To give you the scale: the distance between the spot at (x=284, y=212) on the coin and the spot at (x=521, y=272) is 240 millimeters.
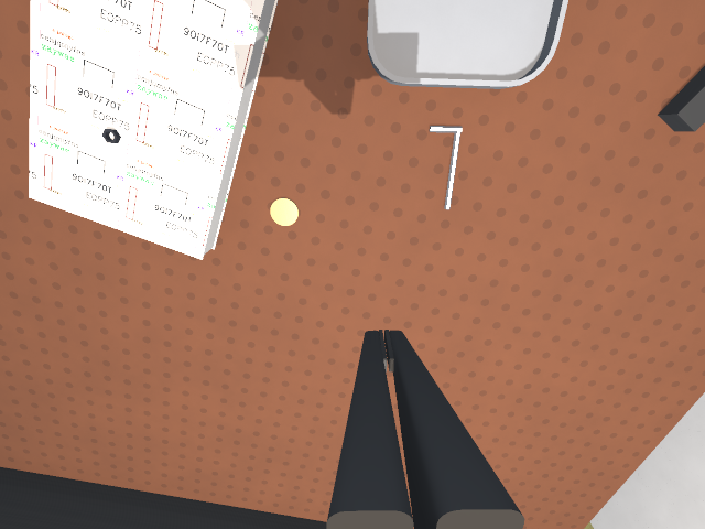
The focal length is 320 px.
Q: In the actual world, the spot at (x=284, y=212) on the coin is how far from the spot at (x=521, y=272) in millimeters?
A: 240
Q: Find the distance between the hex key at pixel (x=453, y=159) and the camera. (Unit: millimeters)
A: 278
